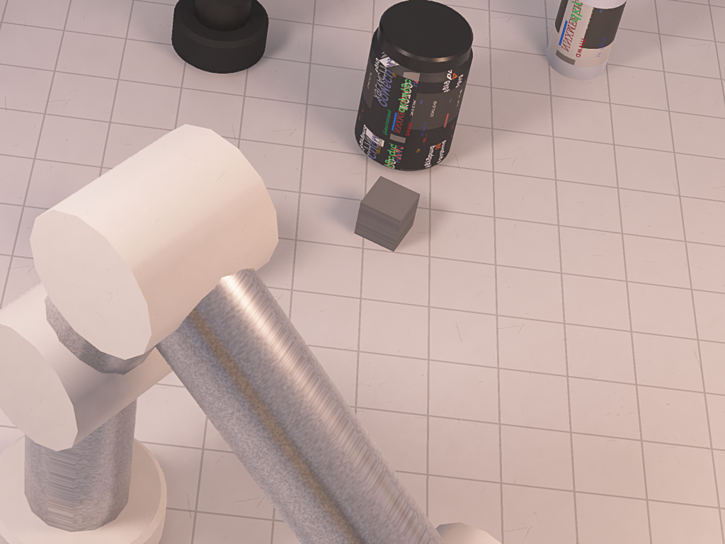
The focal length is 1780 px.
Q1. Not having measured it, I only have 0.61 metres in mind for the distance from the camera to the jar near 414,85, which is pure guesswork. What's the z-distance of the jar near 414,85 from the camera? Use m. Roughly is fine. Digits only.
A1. 1.36

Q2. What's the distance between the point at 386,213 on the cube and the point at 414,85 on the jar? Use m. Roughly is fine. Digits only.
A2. 0.1

